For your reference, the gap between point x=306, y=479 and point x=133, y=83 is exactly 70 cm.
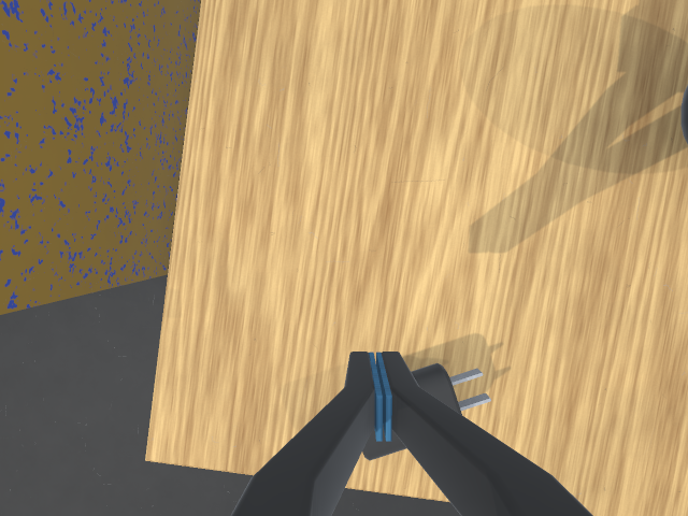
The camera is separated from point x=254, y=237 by 20 cm.
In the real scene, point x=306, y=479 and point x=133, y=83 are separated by 70 cm, point to point.
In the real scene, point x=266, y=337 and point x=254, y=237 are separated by 5 cm, point to point.
